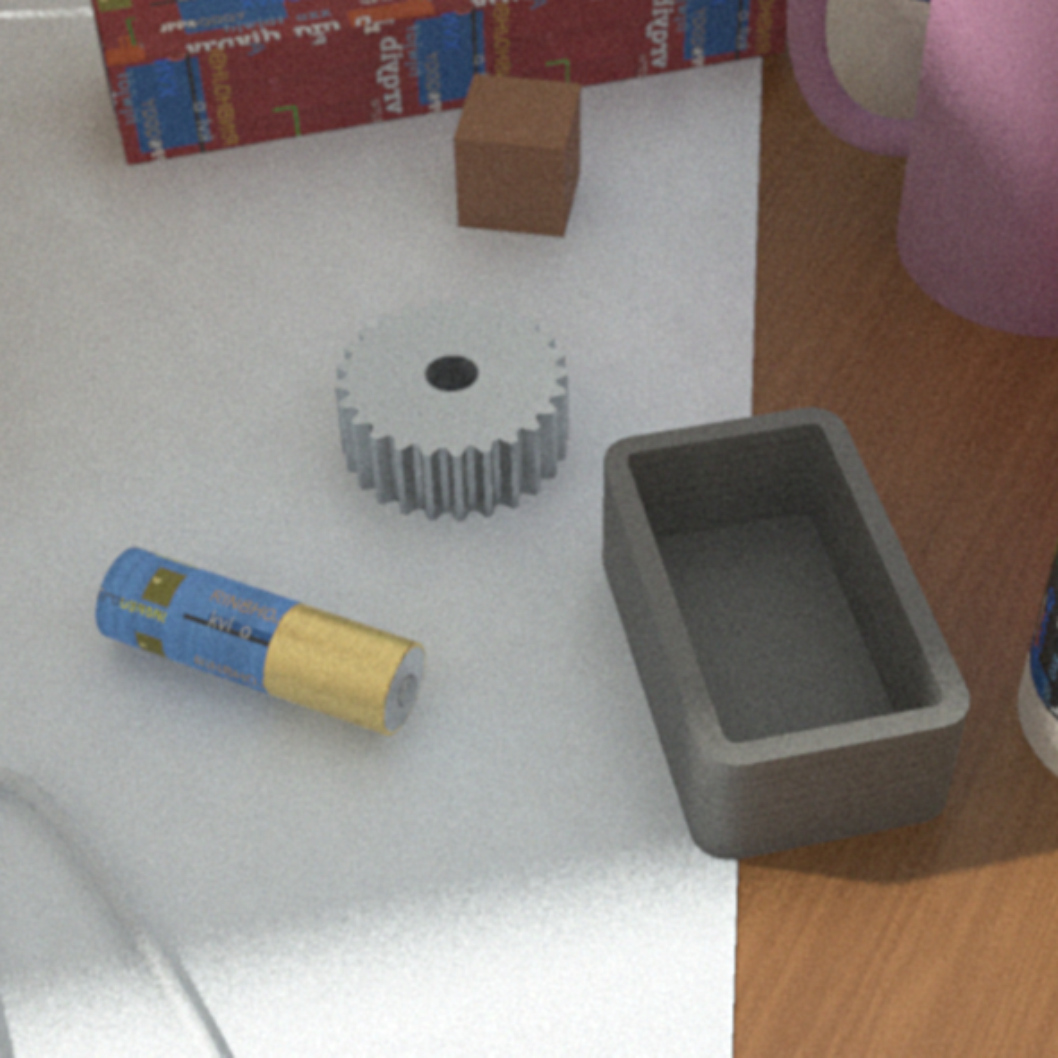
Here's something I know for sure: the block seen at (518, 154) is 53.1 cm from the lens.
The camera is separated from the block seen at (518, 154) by 53.1 cm.
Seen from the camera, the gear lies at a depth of 47.2 cm.
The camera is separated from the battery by 42.8 cm.
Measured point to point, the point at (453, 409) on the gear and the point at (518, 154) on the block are 9.2 cm apart.
